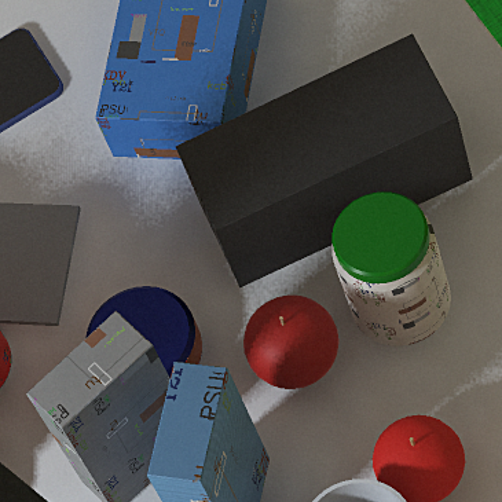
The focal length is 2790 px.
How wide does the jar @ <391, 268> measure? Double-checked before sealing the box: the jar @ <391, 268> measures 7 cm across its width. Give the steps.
True size ≈ 7.0 cm (from the question)
No estimate is needed, so the answer is 7.0 cm.
